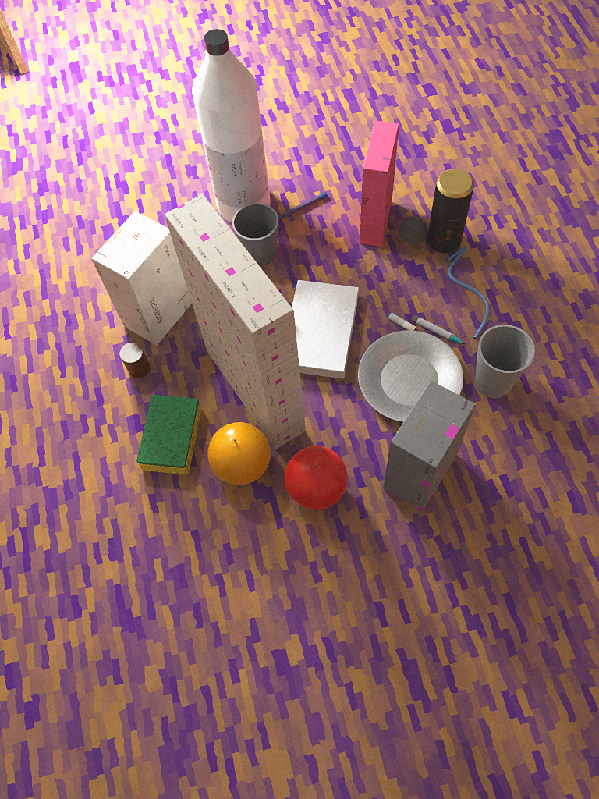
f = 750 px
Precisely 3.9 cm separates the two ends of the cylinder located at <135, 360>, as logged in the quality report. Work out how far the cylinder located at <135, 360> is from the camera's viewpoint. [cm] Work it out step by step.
True size: about 3.9 cm (your figure)
Edges: (127, 344), (143, 376)
Size in the image = sqrt((143 - 127)^2 + (376 - 344)^2) = 36 px
Distance from the camera = focal length * true size / size in the image = 750 * 3.9 / 36 = 81.2 cm
